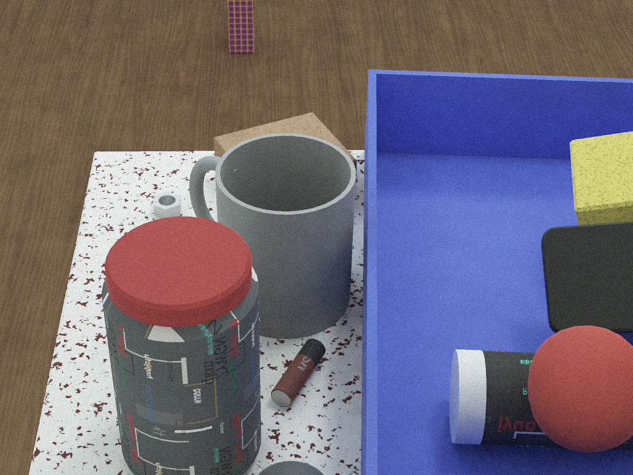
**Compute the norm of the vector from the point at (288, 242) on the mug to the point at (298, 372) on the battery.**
8.1 cm

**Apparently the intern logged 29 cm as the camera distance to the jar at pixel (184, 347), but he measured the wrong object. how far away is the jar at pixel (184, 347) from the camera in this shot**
56.6 cm

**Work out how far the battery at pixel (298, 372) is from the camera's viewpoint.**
70 cm

